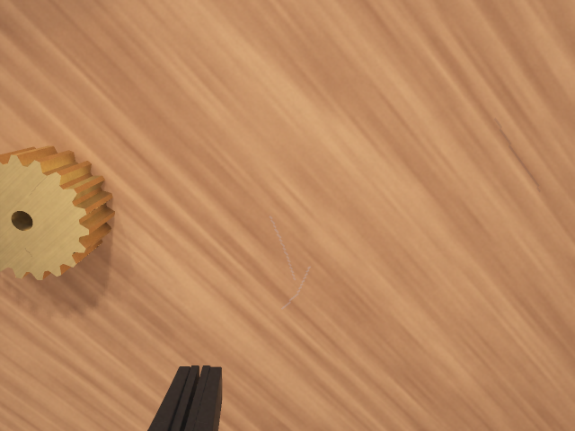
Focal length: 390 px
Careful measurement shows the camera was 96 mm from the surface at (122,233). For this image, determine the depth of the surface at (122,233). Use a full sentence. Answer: The camera is separated from the surface at (122,233) by 96 mm.
